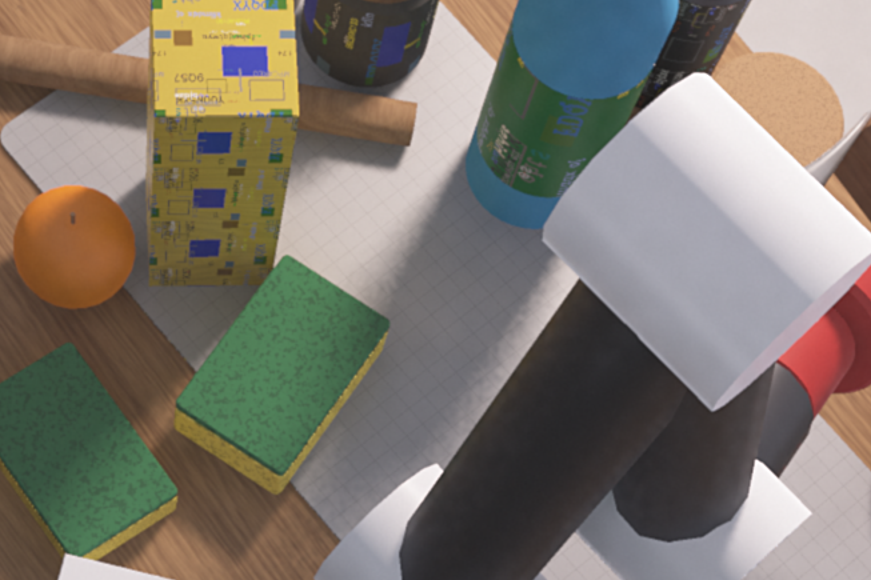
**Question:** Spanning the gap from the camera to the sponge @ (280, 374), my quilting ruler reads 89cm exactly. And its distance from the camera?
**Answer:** 89cm.

